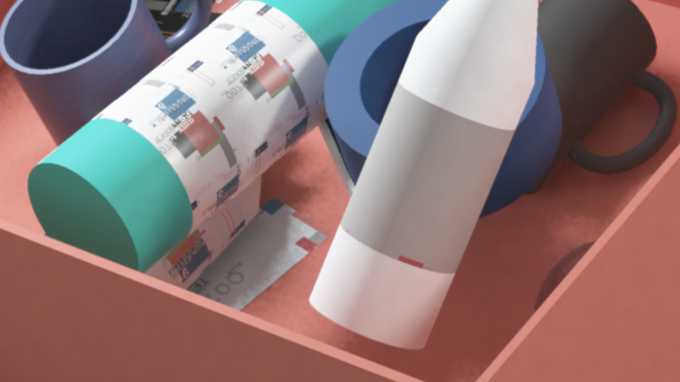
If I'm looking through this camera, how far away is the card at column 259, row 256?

The card at column 259, row 256 is at a depth of 1.78 metres.

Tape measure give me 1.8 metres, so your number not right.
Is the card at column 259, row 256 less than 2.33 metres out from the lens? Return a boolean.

True

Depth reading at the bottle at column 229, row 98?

The depth at the bottle at column 229, row 98 is 1.65 metres.

